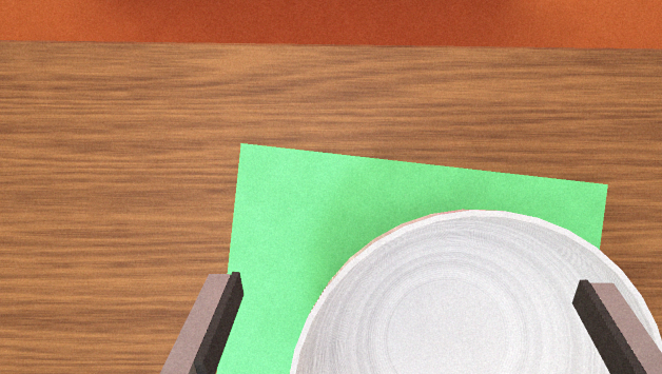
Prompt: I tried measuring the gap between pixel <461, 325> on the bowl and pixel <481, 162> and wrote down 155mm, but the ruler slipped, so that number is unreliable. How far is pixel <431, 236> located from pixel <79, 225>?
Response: ~239mm

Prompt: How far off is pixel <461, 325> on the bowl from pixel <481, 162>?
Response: ~113mm

